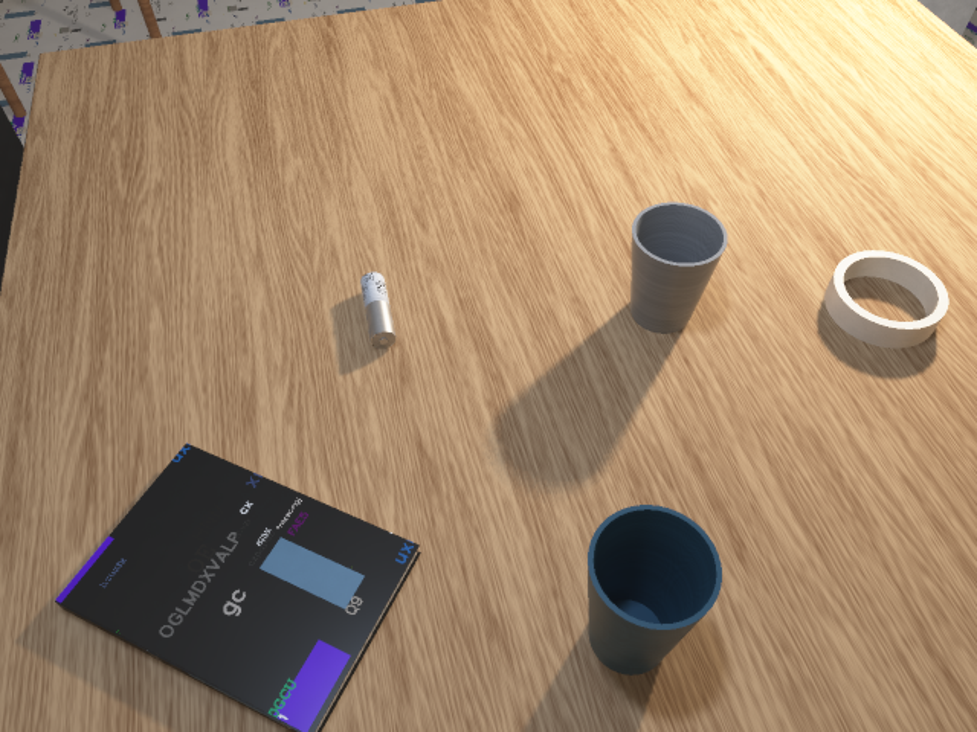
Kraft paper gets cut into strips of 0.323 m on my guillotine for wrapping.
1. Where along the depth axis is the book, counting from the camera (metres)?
0.513
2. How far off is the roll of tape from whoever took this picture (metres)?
0.693
